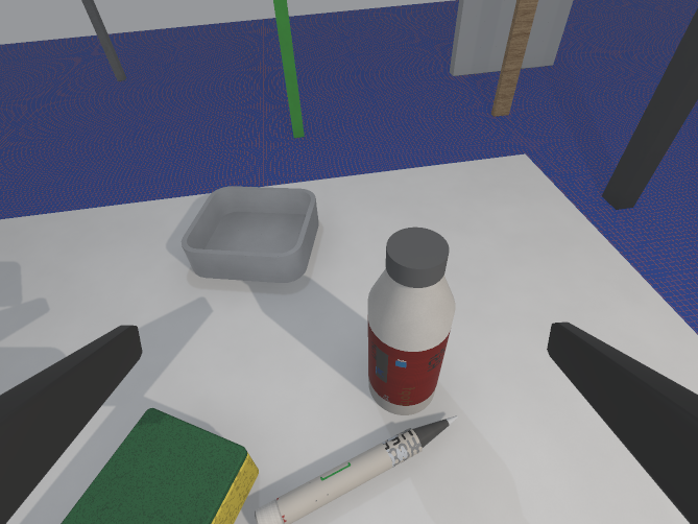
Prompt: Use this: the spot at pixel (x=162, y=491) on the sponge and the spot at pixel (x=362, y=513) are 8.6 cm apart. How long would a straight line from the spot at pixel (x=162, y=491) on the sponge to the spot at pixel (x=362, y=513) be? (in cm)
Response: 8.6 cm

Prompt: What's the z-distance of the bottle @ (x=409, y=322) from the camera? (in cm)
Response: 15 cm

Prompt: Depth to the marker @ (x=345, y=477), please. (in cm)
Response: 17.2 cm

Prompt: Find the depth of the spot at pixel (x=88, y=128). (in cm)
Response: 176 cm

